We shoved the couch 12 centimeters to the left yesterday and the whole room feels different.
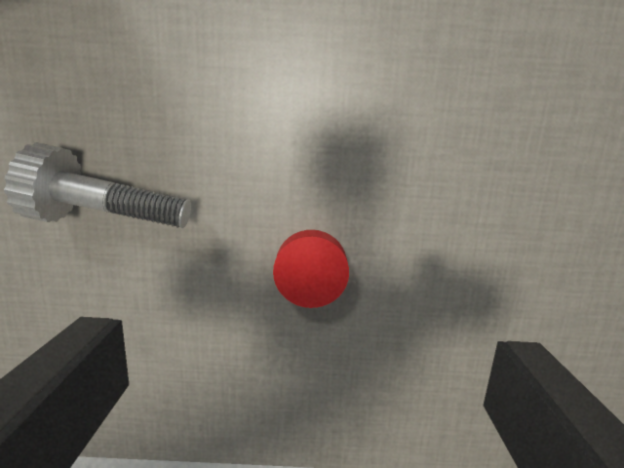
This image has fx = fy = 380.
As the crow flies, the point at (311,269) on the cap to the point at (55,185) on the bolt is 13 centimeters.
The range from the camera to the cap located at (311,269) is 21 centimeters.
